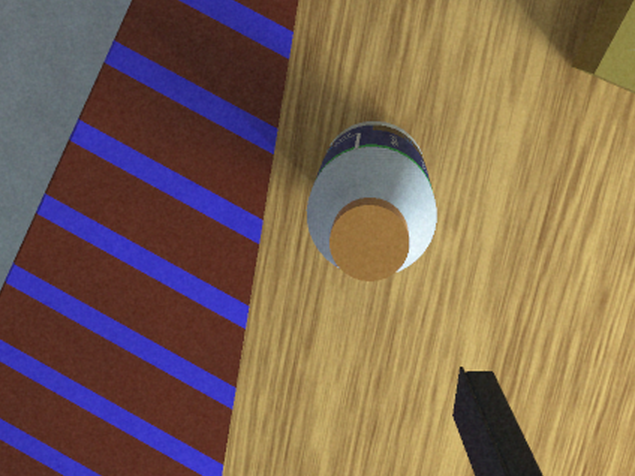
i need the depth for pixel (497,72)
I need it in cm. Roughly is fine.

43 centimeters

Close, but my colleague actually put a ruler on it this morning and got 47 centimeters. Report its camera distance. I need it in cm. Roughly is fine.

47 centimeters

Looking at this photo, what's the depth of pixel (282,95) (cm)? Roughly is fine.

48 centimeters

